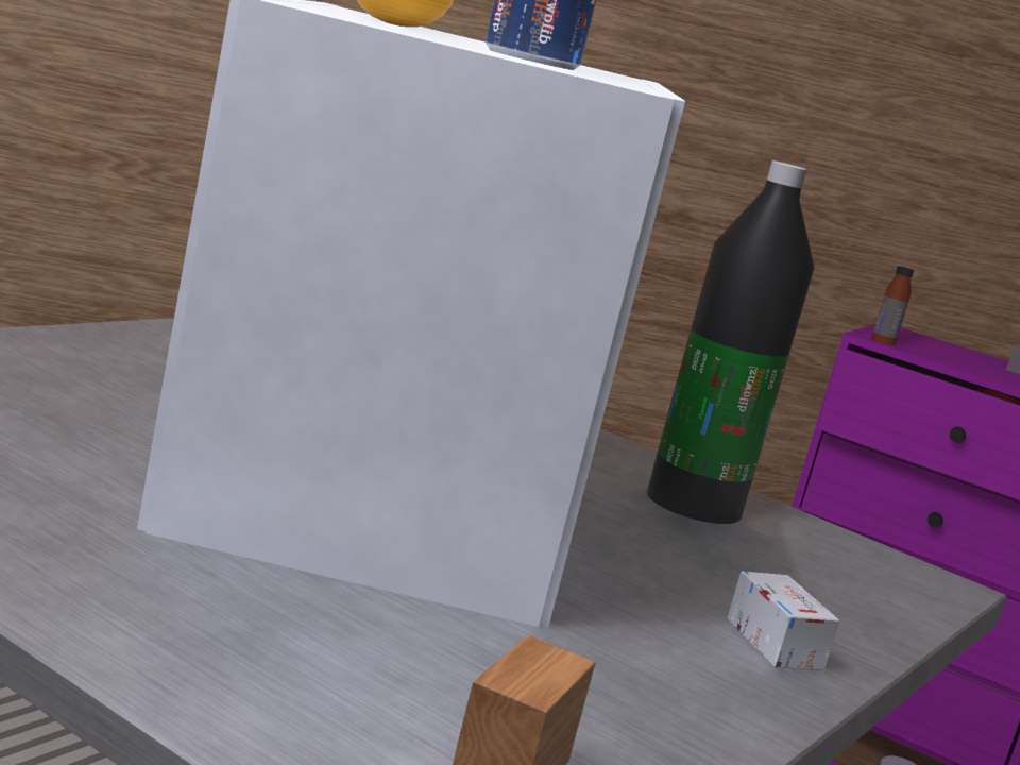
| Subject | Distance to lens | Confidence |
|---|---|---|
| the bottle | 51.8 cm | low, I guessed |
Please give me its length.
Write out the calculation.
Depth ≈ 119.3 cm
Edges: (688, 516), (790, 165)
Size in the image = √((790 − 688)² + (516 − 165)²) = 366 px
Focal length ≈ 1400 px
True size = depth × size in the image ÷ focal length = 119.3 × 366 ÷ 1400 = 31.2 cm
